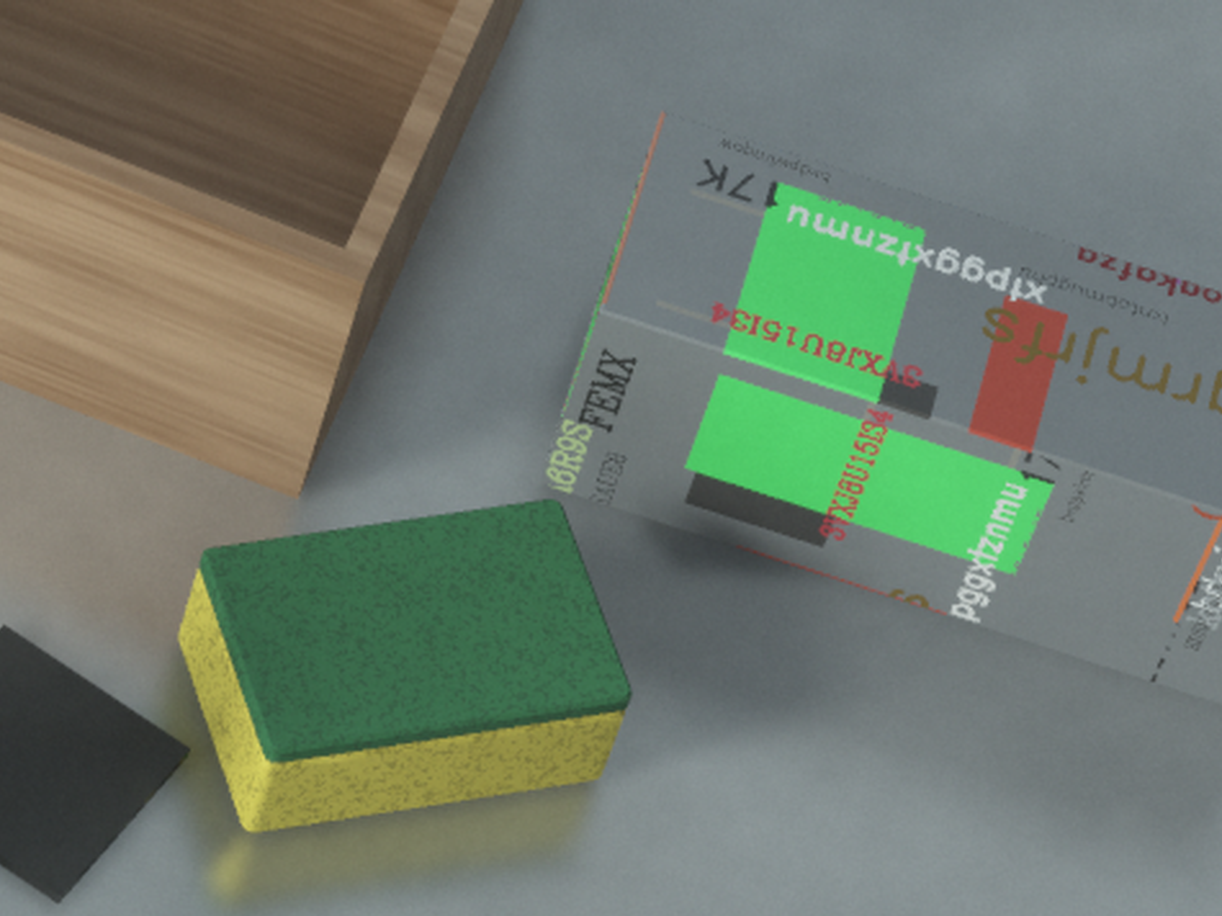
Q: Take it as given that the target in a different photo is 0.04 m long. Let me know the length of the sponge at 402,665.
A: 0.1 m
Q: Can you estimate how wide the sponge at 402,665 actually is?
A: 0.07 m
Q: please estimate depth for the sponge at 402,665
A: 1.88 m
